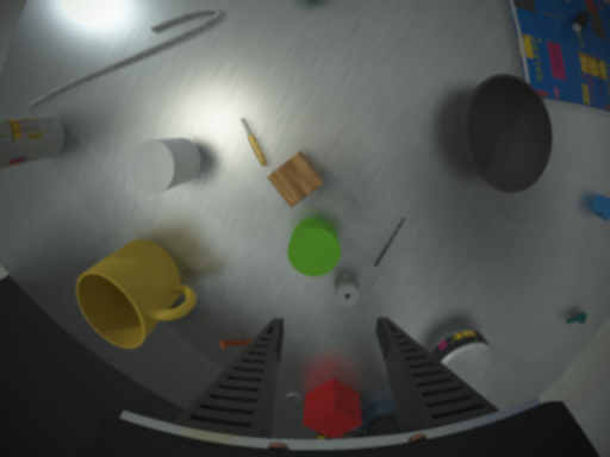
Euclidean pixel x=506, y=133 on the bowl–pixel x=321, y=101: 18.8 cm
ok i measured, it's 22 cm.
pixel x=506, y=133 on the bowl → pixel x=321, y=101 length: 22 cm
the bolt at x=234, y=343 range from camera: 36.2 cm
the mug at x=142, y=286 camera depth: 26.5 cm
